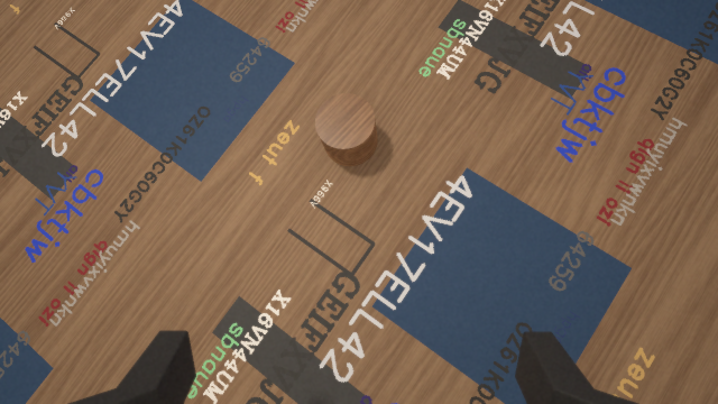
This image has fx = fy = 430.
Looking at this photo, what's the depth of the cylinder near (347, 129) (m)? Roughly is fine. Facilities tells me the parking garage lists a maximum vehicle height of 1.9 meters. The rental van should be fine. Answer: about 0.22 meters
